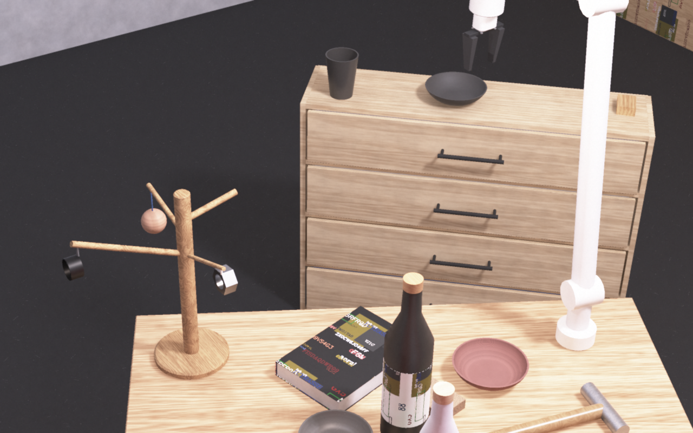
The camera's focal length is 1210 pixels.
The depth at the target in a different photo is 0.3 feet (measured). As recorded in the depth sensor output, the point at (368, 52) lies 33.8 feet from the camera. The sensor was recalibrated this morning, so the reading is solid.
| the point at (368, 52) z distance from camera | 33.8 feet |
